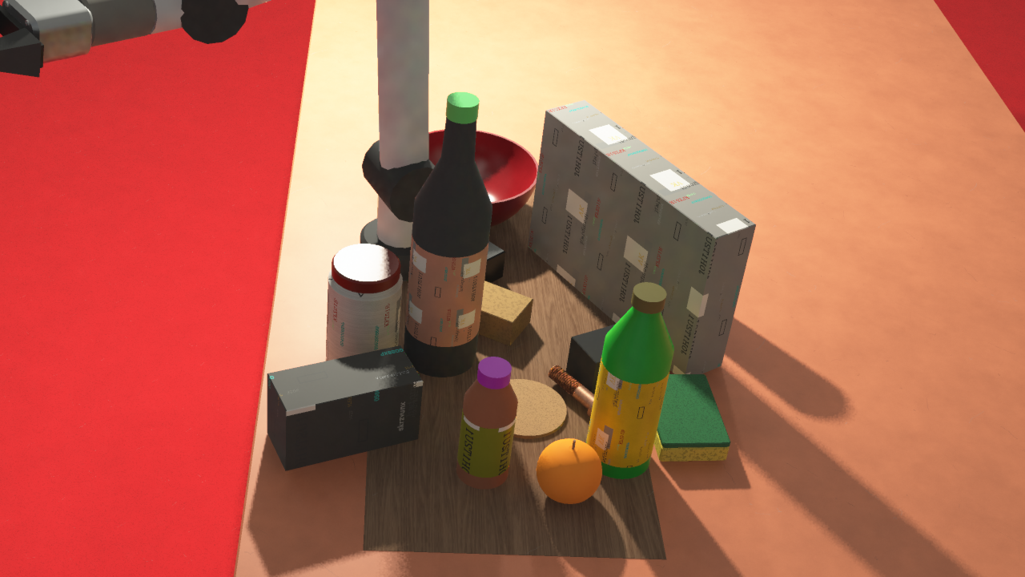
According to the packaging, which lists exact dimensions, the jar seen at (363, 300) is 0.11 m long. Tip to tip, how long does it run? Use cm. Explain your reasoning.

Real size = 11.0 cm (your figure)
Answer: 11.0 cm
